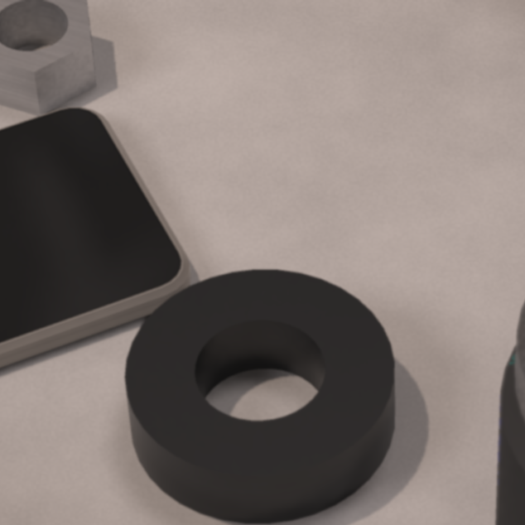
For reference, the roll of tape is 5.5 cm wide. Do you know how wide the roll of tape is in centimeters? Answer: 5.5
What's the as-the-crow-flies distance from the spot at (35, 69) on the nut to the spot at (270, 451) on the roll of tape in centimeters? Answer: 12.6
